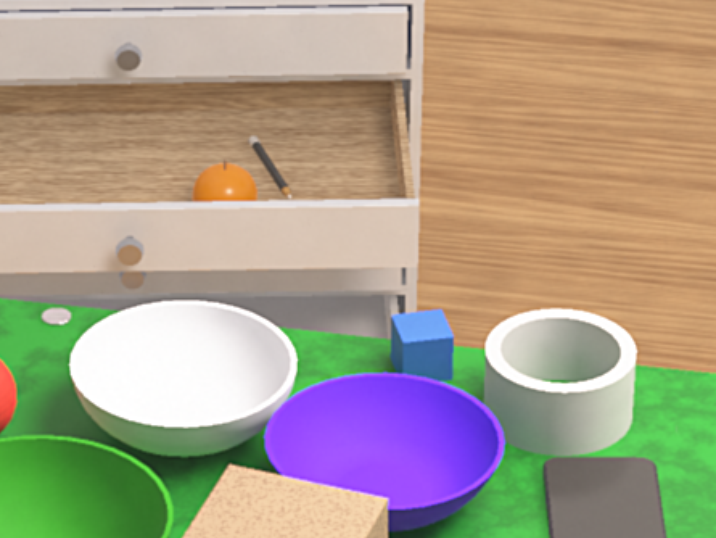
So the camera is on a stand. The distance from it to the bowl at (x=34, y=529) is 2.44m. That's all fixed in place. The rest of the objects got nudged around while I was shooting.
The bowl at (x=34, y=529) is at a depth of 2.44m.
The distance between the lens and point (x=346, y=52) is 4.07m.
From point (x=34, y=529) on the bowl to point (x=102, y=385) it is 0.15m.
